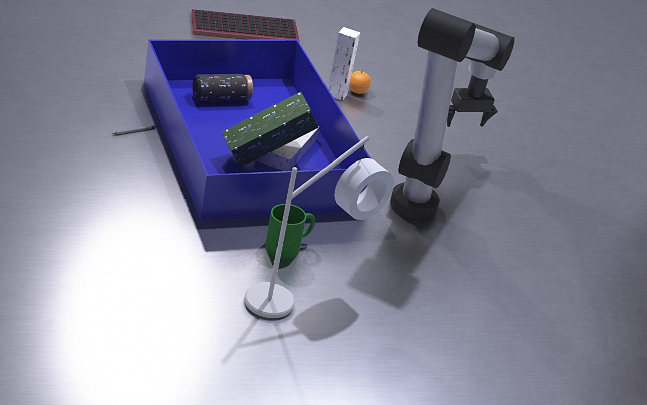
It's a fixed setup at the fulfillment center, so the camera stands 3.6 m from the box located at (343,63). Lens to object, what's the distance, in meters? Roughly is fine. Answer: 3.6 m
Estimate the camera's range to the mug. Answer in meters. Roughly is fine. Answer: approximately 2.9 m
